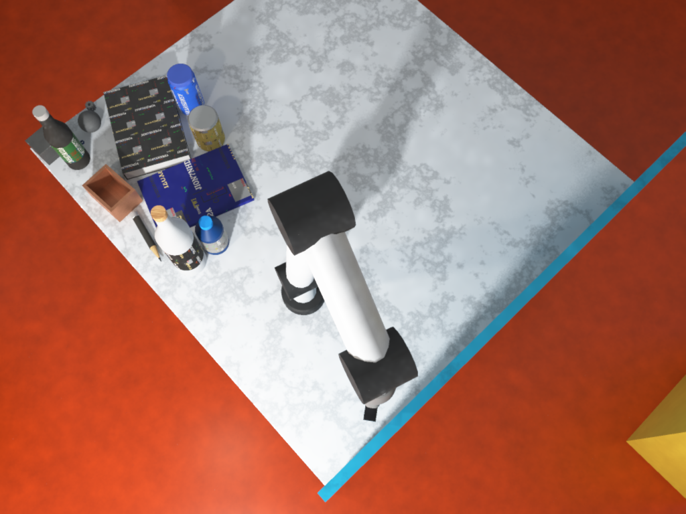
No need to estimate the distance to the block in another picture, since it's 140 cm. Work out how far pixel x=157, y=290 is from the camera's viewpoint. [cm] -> 157 cm
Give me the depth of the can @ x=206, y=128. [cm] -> 159 cm
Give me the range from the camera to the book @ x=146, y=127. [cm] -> 167 cm
